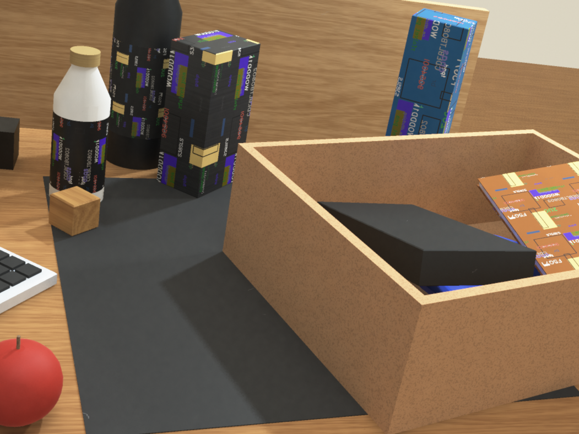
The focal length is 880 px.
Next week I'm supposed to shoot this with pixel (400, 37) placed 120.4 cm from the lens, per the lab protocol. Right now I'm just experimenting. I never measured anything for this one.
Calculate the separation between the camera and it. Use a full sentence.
Pixel (400, 37) sits 140 cm from the camera.

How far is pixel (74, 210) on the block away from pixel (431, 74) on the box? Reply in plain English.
Straight-line distance, pixel (74, 210) on the block to pixel (431, 74) on the box: 49.7 cm.

